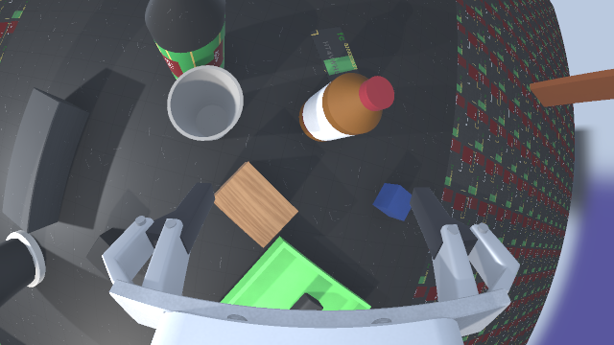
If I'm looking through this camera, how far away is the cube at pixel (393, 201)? 34 centimetres
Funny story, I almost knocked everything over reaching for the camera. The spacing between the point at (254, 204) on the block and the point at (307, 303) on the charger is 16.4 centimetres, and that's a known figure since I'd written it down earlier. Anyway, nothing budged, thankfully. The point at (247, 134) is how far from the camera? 31.5 centimetres
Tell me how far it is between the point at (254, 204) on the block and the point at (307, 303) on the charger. 16.4 centimetres
